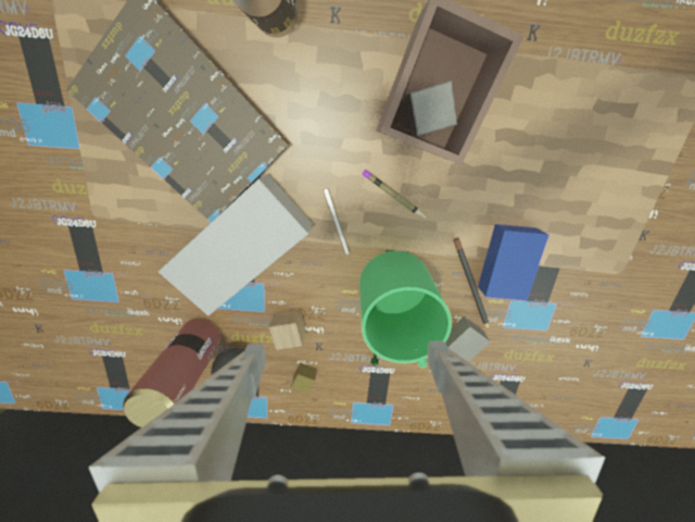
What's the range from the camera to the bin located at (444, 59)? 12.7 in
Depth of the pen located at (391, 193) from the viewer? 14.5 in
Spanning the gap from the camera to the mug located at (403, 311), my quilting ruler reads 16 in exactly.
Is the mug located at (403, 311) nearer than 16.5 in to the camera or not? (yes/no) yes
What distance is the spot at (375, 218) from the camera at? 14.4 in
